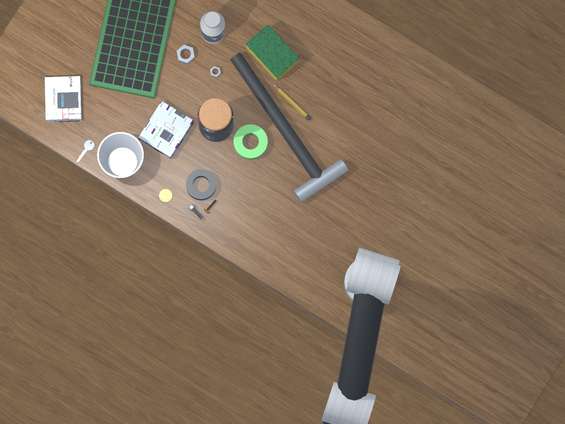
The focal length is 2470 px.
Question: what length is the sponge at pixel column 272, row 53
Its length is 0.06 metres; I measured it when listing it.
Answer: According to the information above, 0.06 metres.

